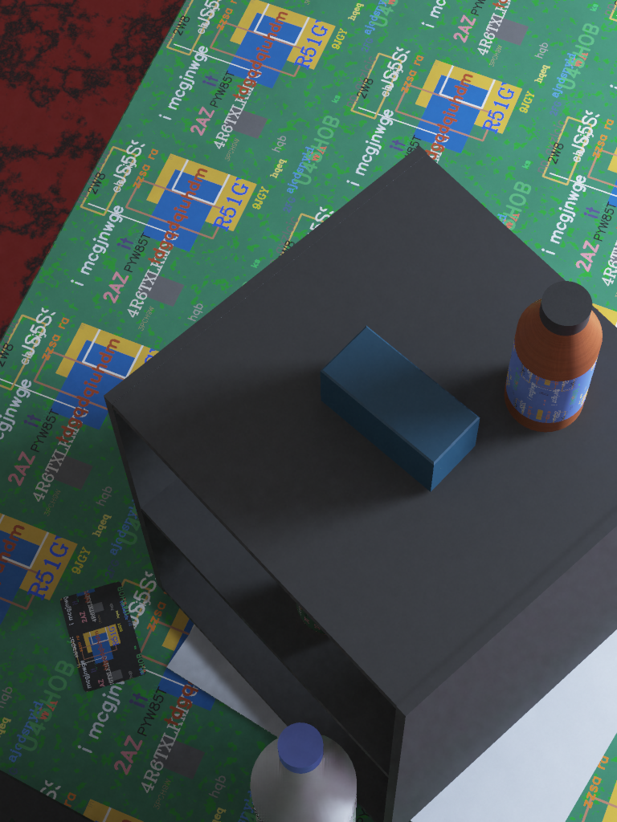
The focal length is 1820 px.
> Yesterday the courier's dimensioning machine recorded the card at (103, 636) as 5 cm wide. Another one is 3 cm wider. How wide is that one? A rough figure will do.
8 cm
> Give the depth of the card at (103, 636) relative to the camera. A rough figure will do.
Roughly 142 cm
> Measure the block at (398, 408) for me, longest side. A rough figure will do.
Roughly 10 cm
